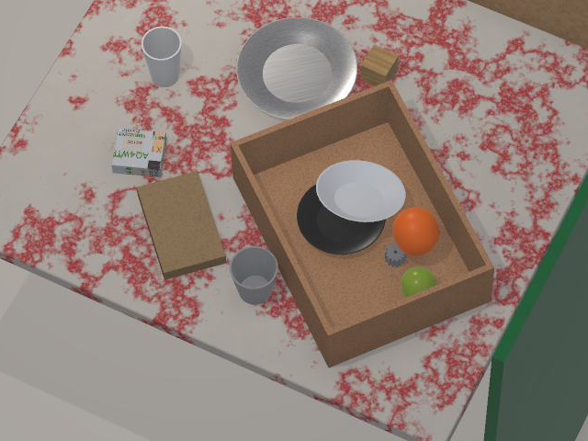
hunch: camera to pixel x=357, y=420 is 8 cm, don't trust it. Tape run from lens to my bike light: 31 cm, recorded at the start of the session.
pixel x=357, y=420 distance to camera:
537 cm
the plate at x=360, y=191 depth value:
468 cm
